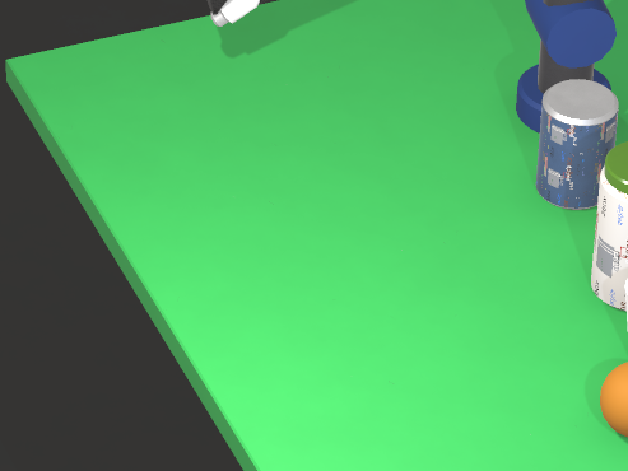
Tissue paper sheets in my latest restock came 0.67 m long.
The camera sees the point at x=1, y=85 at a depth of 5.47 m.
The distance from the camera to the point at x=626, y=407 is 3.76 m.
